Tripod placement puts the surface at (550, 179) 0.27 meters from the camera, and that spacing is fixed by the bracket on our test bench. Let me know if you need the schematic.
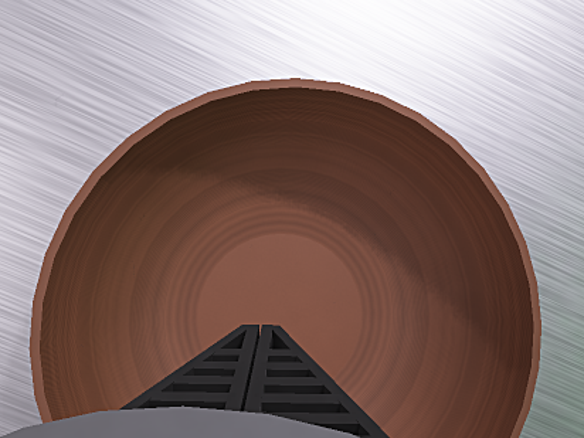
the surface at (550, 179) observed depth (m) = 0.27
